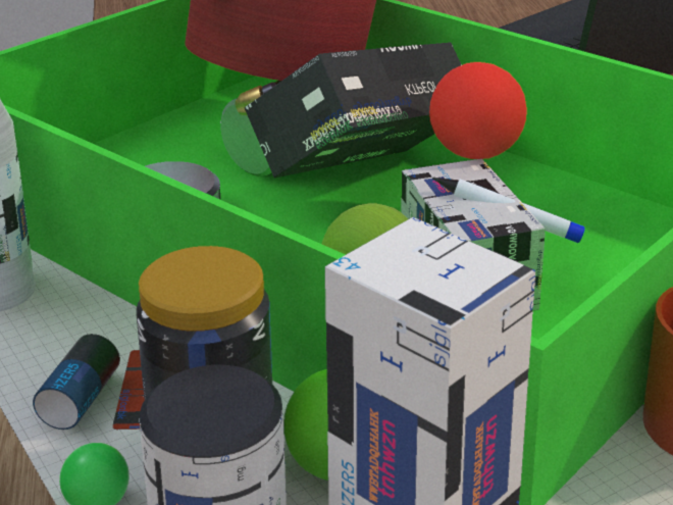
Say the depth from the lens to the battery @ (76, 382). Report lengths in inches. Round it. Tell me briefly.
Somewhere near 30 inches.
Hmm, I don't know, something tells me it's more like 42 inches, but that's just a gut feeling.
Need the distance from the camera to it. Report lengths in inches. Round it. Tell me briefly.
Looks like 30 inches.
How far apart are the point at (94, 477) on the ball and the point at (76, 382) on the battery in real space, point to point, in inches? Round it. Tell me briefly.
roughly 4 inches
